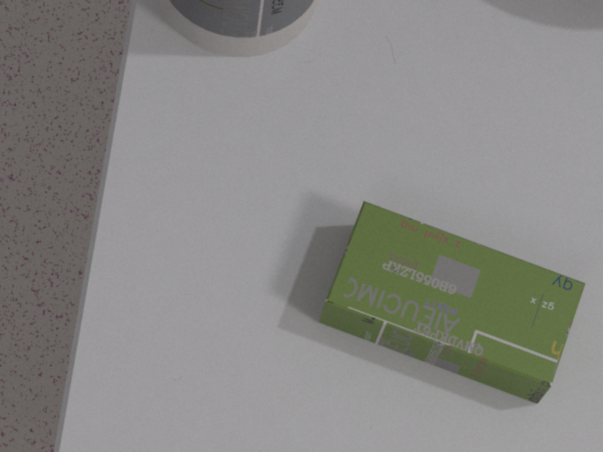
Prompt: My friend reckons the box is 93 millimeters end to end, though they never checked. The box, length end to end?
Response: 79 millimeters

